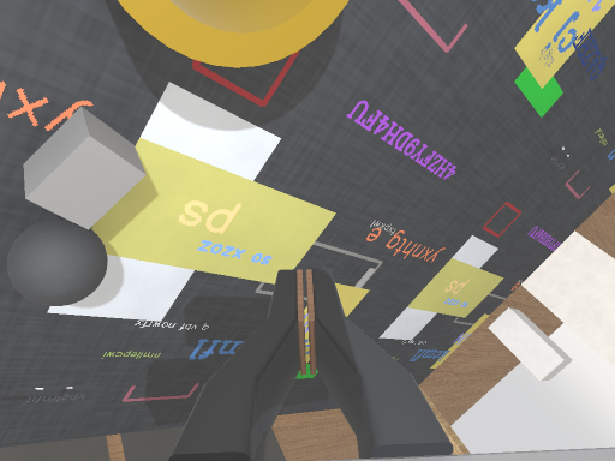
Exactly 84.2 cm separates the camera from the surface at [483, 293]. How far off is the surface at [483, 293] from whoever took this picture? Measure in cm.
84.2
